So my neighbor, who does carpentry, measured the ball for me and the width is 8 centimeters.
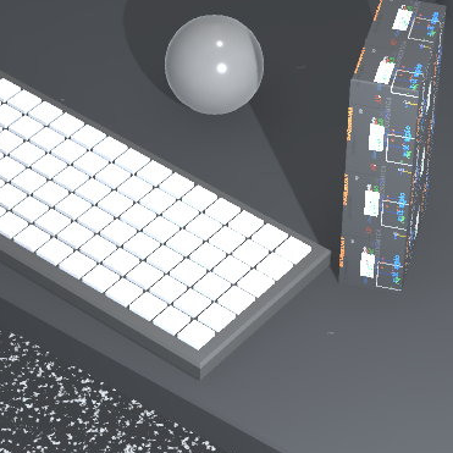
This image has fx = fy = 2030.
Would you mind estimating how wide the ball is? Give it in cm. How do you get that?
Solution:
Real size = 8.0 cm (as stated)
There's nothing to calculate: the width is 8.0 cm.
